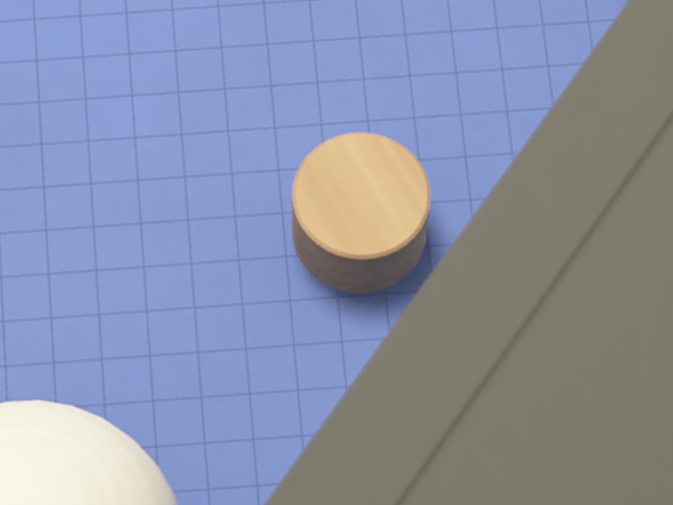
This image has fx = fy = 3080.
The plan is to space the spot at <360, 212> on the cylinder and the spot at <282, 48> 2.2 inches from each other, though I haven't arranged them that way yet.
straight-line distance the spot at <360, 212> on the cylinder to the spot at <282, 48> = 2.3 inches
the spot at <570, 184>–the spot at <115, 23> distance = 14.7 inches
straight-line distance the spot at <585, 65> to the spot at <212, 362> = 13 inches
